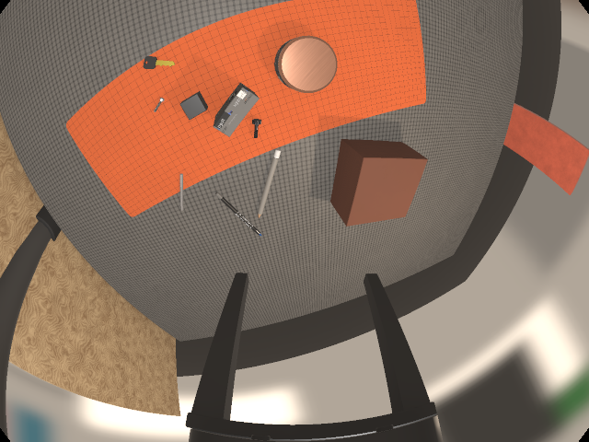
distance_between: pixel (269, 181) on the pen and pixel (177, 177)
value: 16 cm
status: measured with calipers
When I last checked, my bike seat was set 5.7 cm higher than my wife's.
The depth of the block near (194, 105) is 25 cm.
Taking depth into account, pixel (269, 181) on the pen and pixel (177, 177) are 16 cm apart.
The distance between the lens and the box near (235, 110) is 23.8 cm.
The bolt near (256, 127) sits 31.3 cm from the camera.
